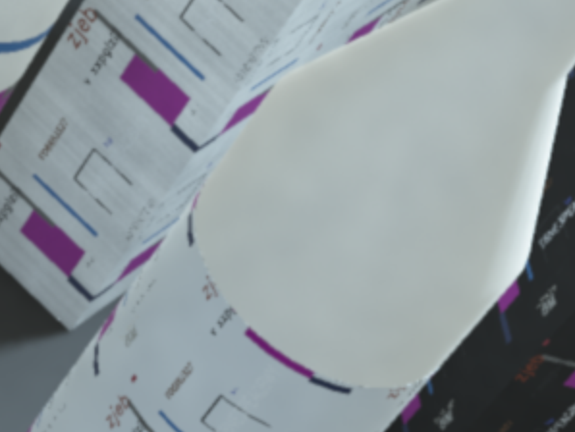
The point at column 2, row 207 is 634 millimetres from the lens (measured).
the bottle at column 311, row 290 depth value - 474 millimetres
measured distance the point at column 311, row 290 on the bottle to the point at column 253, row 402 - 33 millimetres
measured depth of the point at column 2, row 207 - 634 millimetres
